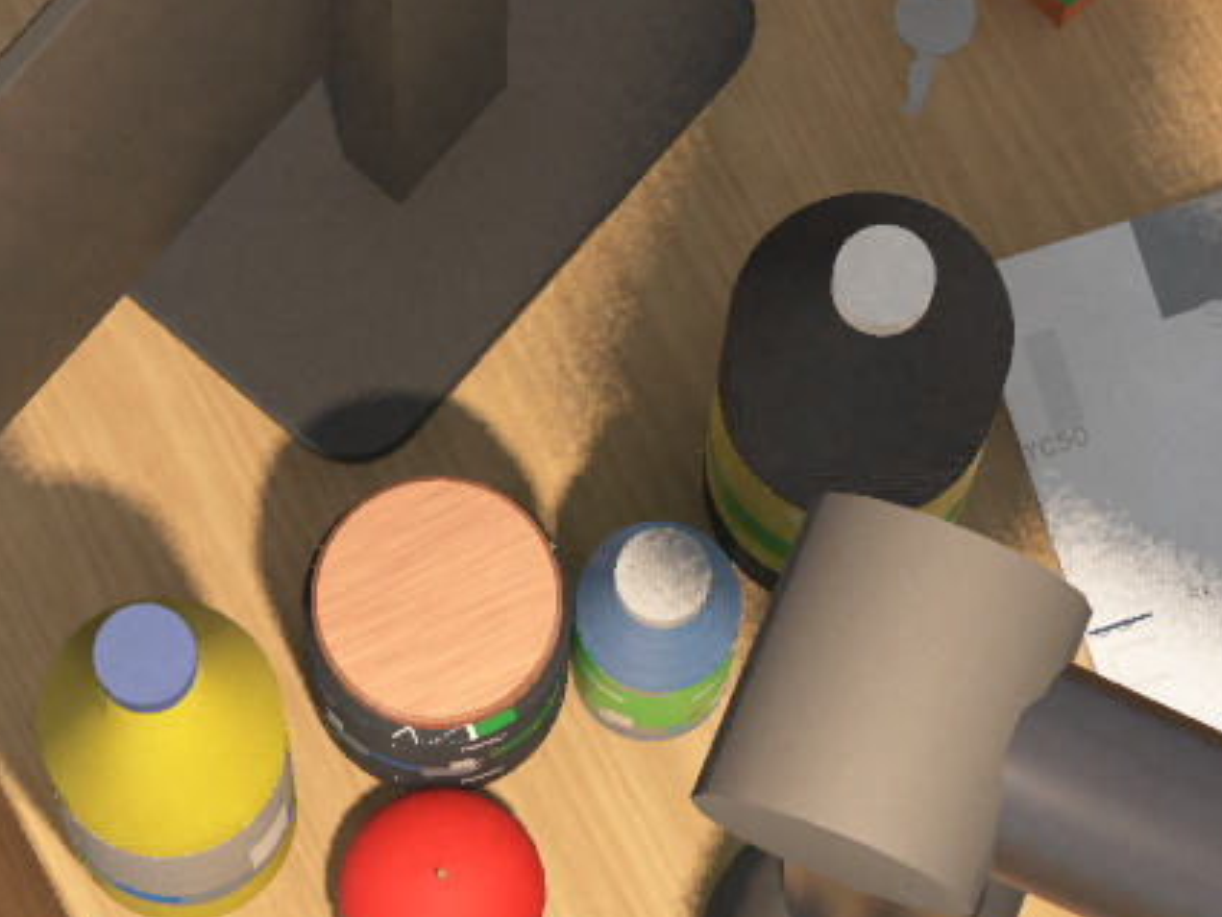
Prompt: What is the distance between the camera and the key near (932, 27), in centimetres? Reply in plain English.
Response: It's about 251 cm away.

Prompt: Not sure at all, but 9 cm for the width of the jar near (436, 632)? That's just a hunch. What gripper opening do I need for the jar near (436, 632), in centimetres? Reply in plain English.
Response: Around 8 cm, I'd say.

